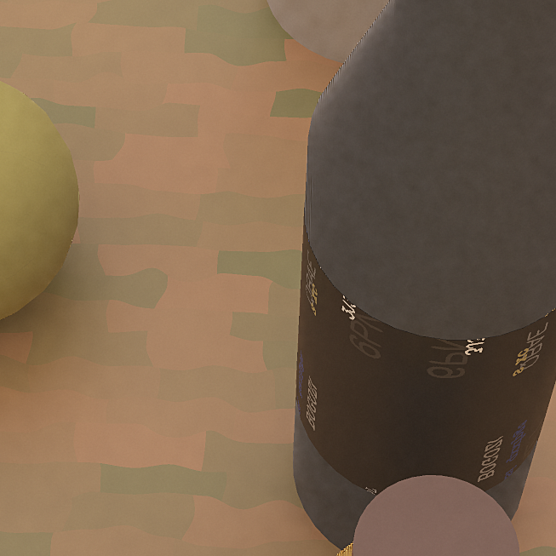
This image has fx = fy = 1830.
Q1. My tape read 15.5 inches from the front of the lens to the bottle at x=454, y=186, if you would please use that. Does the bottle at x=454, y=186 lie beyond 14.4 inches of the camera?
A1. yes

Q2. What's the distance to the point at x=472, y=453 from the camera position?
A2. 19.1 inches

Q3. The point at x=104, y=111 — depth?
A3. 25.2 inches

